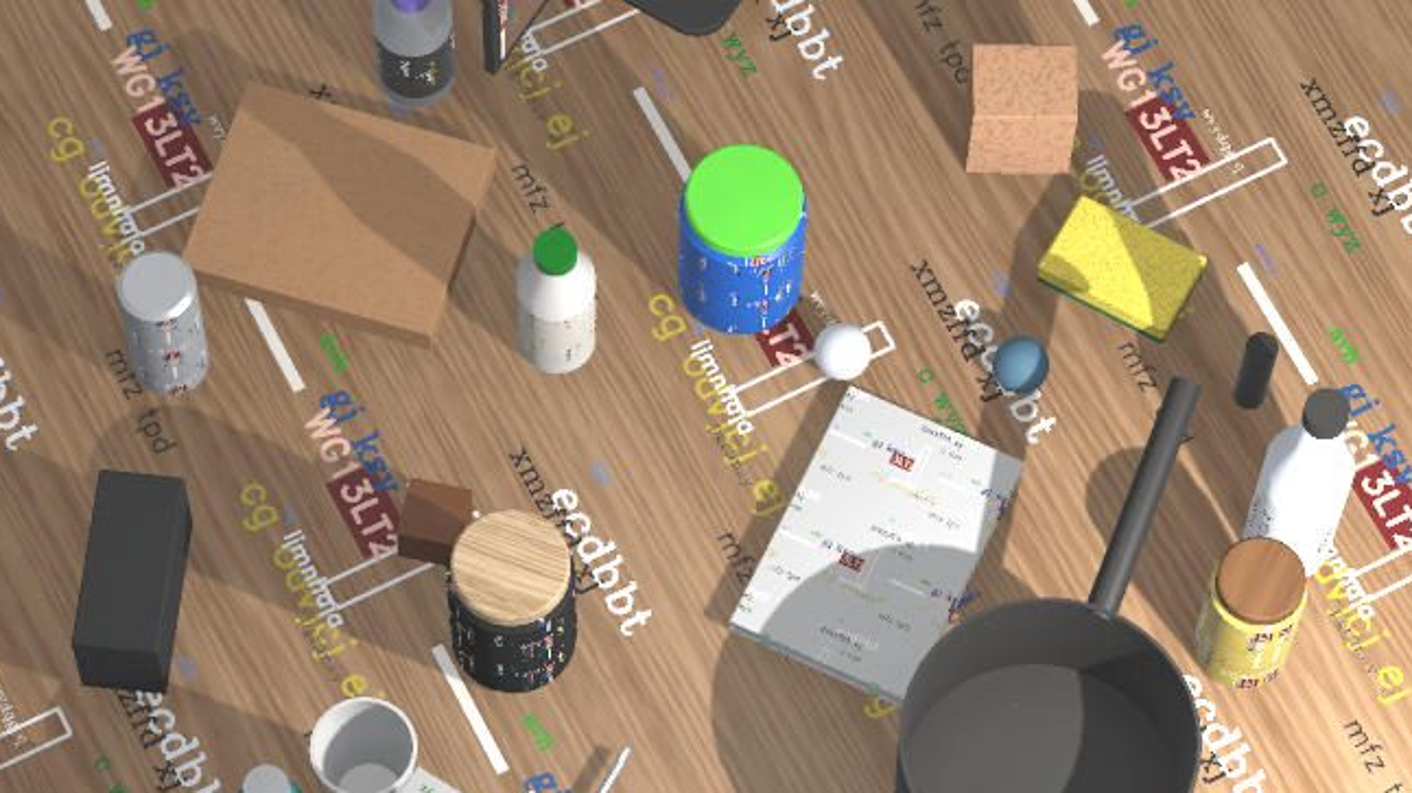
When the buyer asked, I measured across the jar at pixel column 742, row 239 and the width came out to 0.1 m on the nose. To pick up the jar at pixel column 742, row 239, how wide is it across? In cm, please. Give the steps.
Physical size = 10.0 cm, as given
Answer: 10.0 cm
